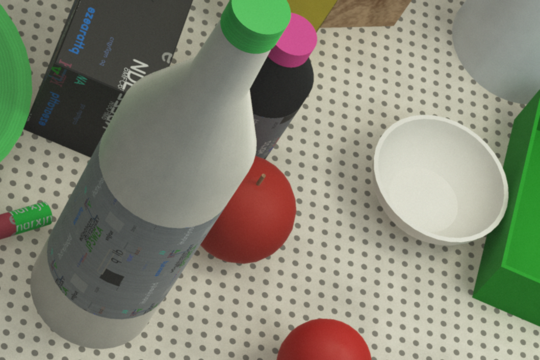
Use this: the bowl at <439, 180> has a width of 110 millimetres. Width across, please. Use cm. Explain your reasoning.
Actual span ≈ 11.0 cm (your figure)
No estimate is needed, so the answer is 11.0 cm.
